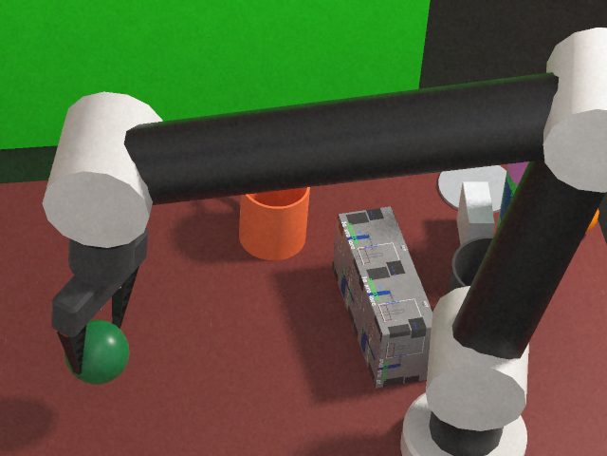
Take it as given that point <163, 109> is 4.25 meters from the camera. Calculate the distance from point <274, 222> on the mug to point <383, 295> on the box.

0.2 meters

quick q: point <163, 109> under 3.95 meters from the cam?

no

